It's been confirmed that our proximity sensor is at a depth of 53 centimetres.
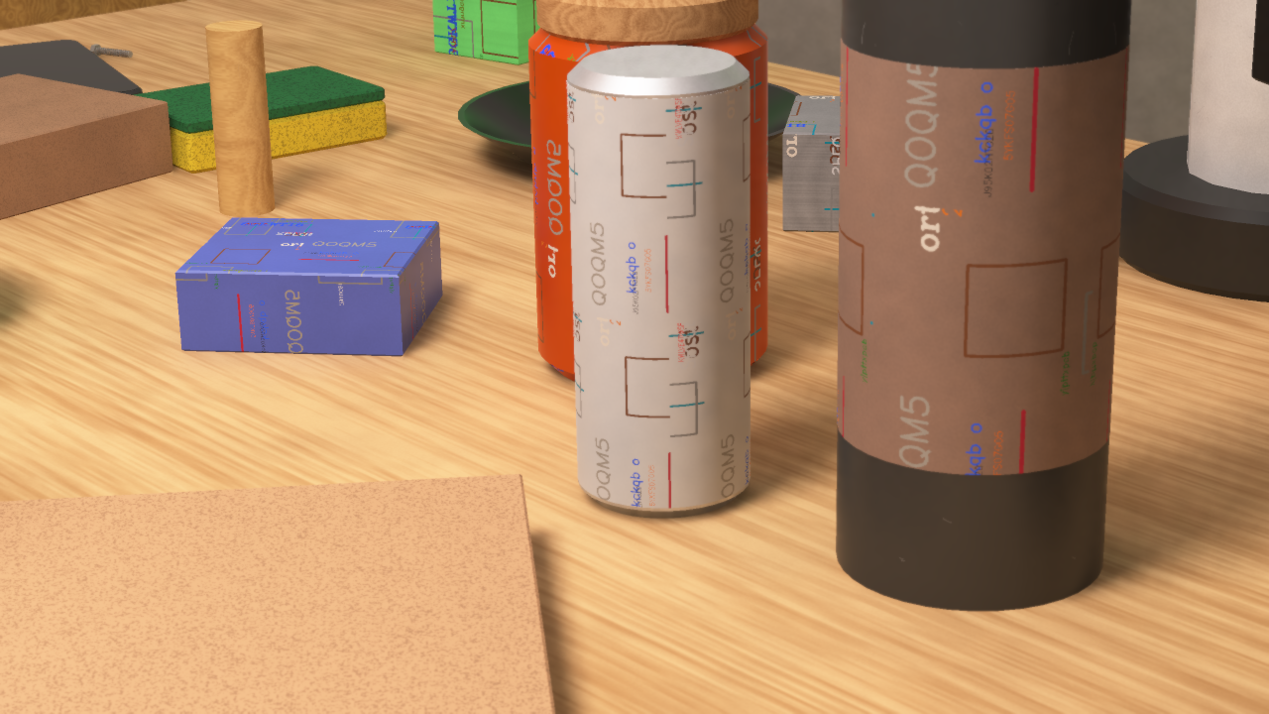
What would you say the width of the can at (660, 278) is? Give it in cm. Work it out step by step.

Depth ≈ 70.2 cm
Edges: (572, 282), (749, 280)
Apparent size = √((749 - 572)² + (282 - 280)²) = 177 px
Focal length ≈ 2390 px
Physical size = depth × apparent size / focal length = 70.2 × 177 / 2390 = 5.2 cm
